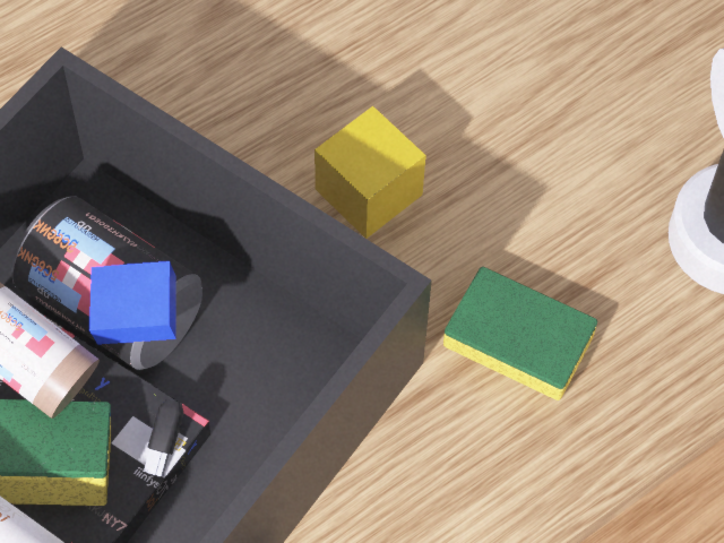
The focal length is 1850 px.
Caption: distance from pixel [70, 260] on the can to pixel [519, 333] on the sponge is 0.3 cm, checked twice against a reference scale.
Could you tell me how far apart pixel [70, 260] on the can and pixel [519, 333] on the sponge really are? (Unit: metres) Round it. I think there's been a mix-up: it looks like 0.3 metres, not 0.3 cm.
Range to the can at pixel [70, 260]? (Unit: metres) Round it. That's 1.21 metres.
